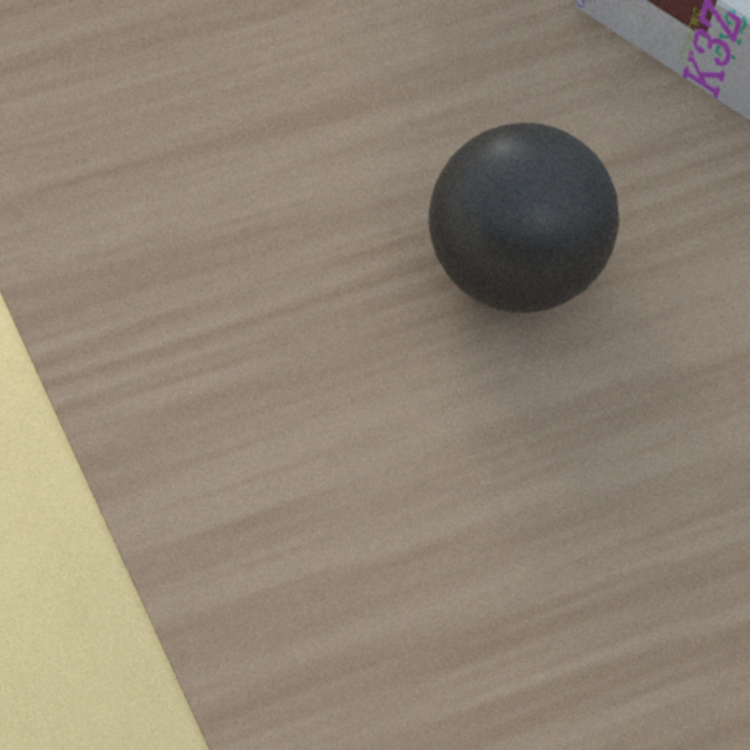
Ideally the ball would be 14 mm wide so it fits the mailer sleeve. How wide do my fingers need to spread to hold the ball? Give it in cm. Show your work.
Distance ≈ 44.4 cm
Edges: (429, 217), (619, 217)
Size in pixels = 619 − 429 = 190 px
Focal length ≈ 2160 px
True size = distance × size in pixels / focal length = 44.4 × 190 / 2160 = 3.9 cm
